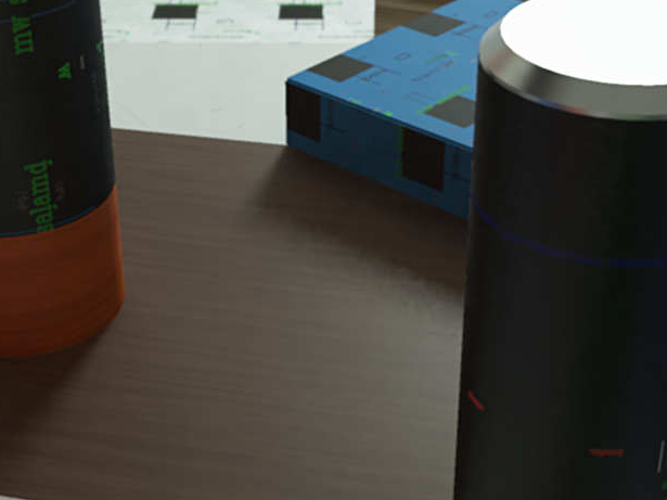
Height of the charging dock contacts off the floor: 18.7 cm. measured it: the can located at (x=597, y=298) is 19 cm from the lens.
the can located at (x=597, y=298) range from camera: 19 cm
